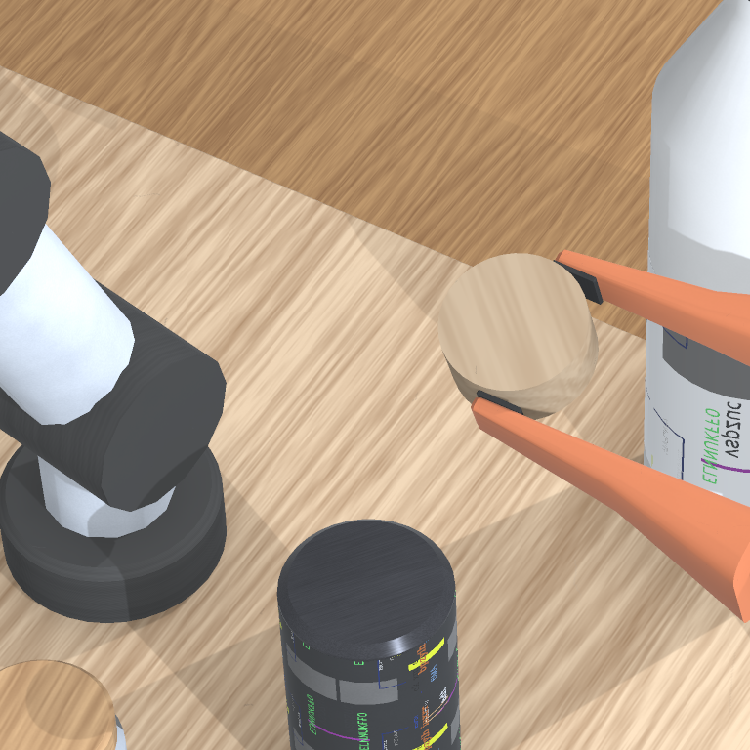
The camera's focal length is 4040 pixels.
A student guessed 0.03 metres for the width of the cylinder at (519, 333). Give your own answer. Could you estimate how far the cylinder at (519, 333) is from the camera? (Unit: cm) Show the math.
Real span ~ 5.0 cm
Edges: (446, 361), (589, 313)
Span in pixels = sqrt((589 - 446)**2 + (361 - 313)**2) = 151 px
Distance = focal length * real span / span in pixels = 4040 * 5.0 / 151 = 133.8 cm
